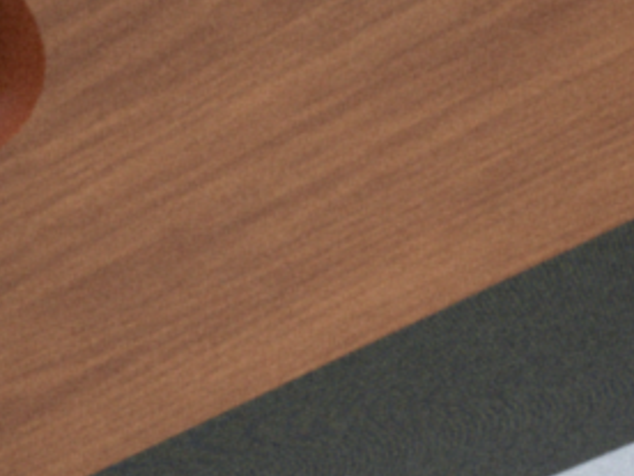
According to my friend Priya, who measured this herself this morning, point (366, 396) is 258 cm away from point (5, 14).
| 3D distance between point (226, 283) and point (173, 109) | 8 cm |
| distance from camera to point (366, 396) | 262 cm |
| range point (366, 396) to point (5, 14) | 258 cm |
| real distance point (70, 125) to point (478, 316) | 224 cm |
